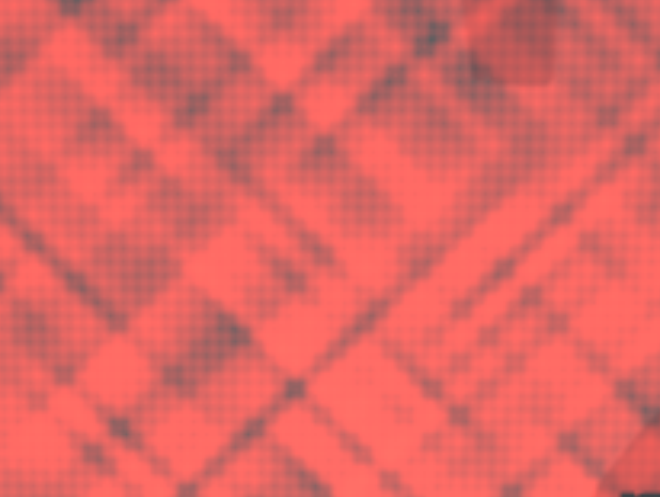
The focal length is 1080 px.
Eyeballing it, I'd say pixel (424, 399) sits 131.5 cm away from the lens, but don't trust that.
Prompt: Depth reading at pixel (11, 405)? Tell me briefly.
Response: The distance between the lens and pixel (11, 405) is 13.8 cm.

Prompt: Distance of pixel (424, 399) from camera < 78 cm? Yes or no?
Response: yes

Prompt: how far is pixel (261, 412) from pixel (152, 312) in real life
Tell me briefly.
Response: Measured in 3D, the distance from pixel (152, 312) to pixel (261, 412) is 1.9 cm.

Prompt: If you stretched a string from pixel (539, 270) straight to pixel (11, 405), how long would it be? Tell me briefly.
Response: The vector from pixel (539, 270) to pixel (11, 405) has a length of 6.9 cm.

